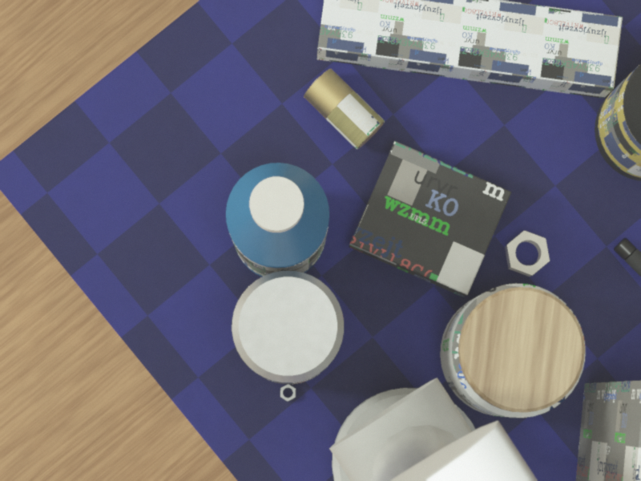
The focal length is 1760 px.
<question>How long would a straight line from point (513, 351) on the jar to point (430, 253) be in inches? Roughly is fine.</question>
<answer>The distance from point (513, 351) on the jar to point (430, 253) is 4 inches.</answer>
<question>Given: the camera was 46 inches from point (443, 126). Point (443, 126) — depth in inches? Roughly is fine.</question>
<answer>The camera is separated from point (443, 126) by 46 inches.</answer>
